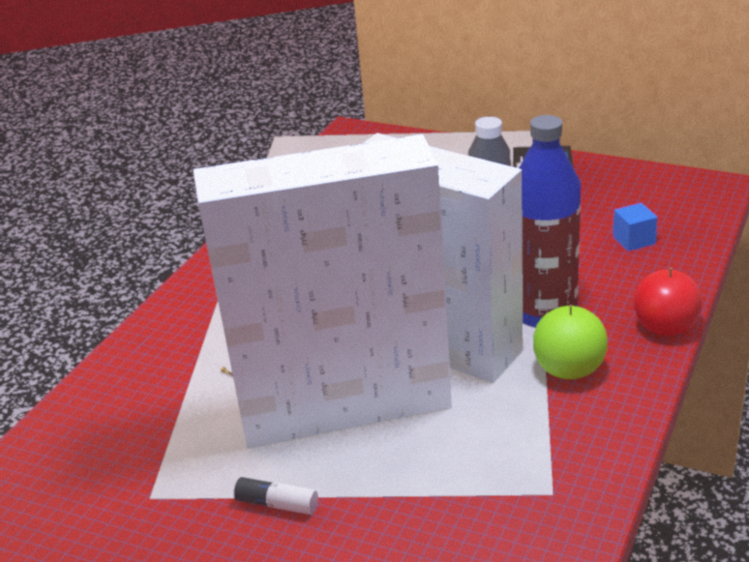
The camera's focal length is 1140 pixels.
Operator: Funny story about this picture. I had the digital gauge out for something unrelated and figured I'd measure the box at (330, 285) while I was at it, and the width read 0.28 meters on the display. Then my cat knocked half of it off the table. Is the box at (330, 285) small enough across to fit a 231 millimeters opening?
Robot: Nope
